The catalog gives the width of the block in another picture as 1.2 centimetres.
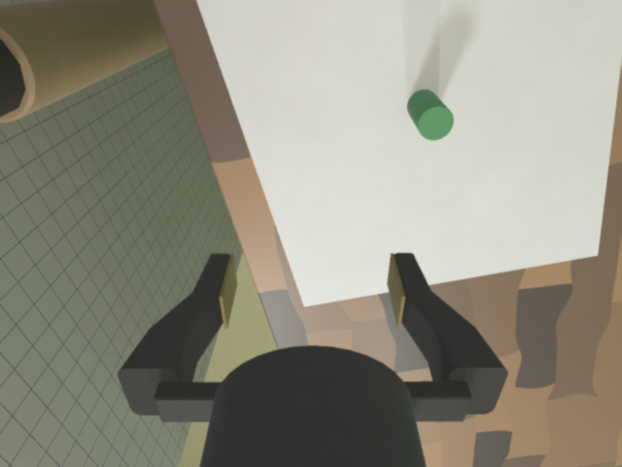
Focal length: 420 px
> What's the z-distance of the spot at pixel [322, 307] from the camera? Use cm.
50.3
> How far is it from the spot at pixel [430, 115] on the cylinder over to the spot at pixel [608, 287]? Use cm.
32.6
